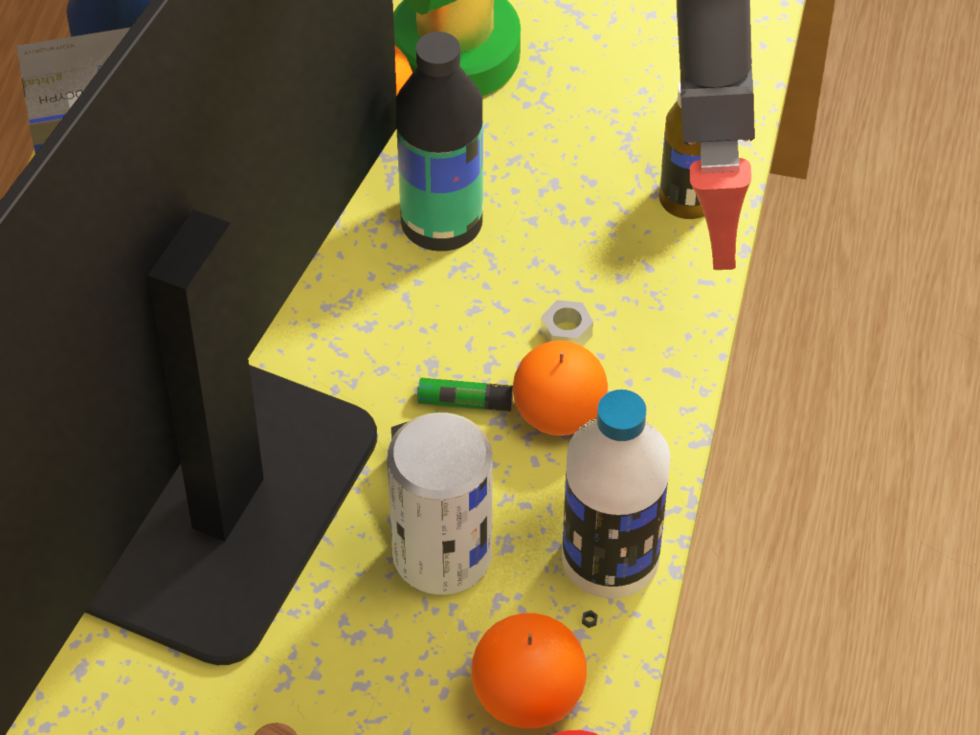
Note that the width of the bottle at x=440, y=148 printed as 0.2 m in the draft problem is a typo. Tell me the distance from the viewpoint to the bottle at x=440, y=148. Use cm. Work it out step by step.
True size ≈ 6.0 cm
Endpoints: (397, 141), (482, 141)
Size in pixels = 482 − 397 = 85 px
Focal length ≈ 2470 px
Distance from the camera = focal length × true size ÷ size in pixels = 2470 × 6.0 ÷ 85 = 174.4 cm
